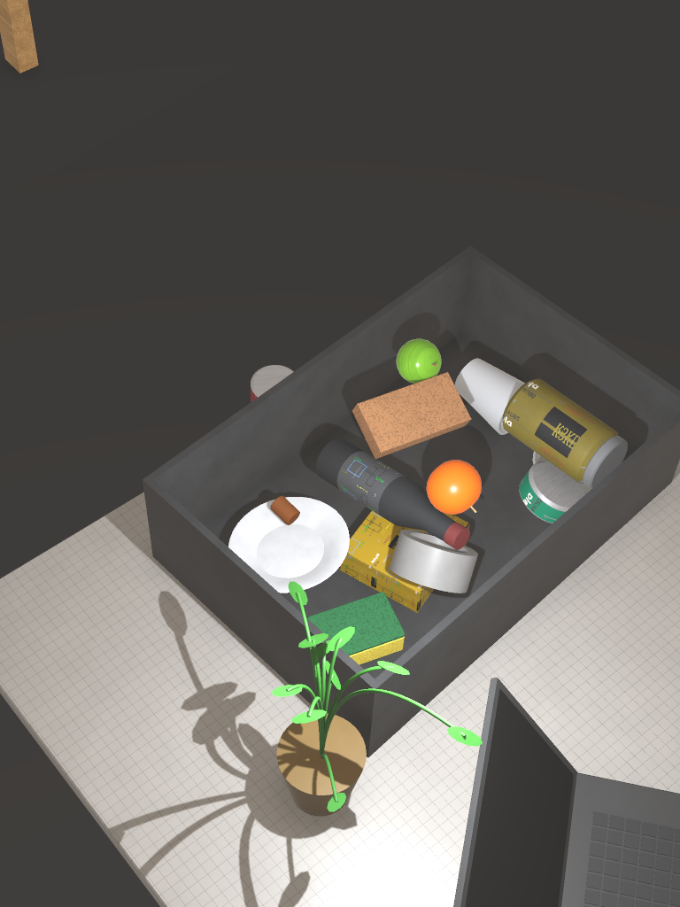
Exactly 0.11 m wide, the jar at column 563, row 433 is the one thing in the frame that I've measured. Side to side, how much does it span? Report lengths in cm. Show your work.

Physical size ≈ 11.0 cm (your figure)
Answer: 11.0 cm
